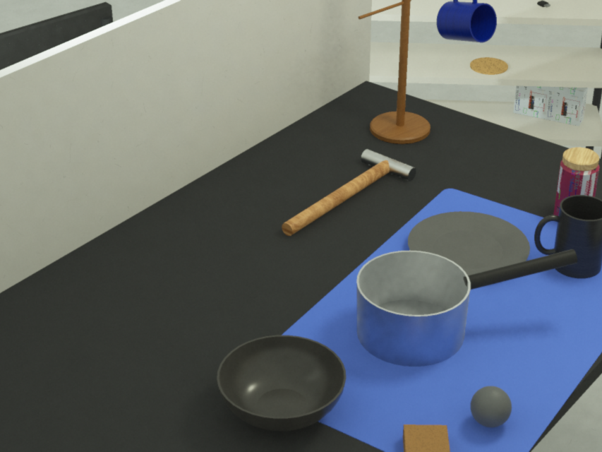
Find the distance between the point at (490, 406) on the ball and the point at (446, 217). 1.8 ft
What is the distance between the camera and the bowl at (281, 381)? 5.6 ft
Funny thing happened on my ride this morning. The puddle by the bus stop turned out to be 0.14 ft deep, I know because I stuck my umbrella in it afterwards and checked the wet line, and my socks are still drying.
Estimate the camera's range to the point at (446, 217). 6.8 ft
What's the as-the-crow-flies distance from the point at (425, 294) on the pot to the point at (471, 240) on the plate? 0.7 ft
